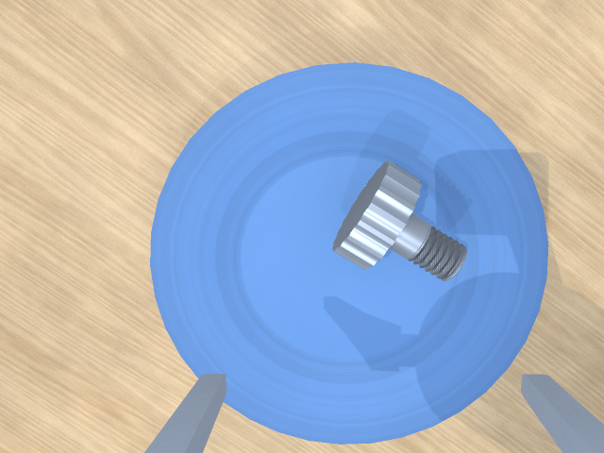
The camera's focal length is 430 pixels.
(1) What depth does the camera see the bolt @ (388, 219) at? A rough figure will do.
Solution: 17 cm
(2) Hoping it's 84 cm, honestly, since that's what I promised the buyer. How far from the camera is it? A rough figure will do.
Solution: 17 cm
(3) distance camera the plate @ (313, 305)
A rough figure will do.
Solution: 24 cm
